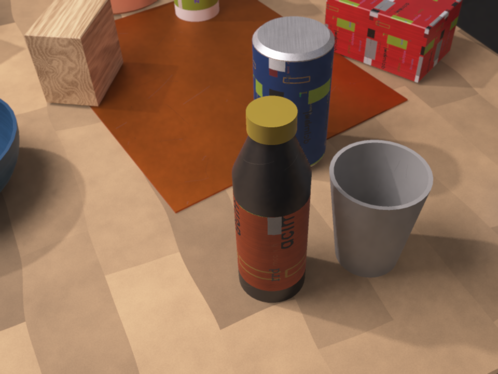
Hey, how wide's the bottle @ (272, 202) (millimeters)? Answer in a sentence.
That'd be about 49mm.

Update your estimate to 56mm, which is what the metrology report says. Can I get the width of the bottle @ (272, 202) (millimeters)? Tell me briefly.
56mm wide.

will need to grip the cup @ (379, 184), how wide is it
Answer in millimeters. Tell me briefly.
74mm

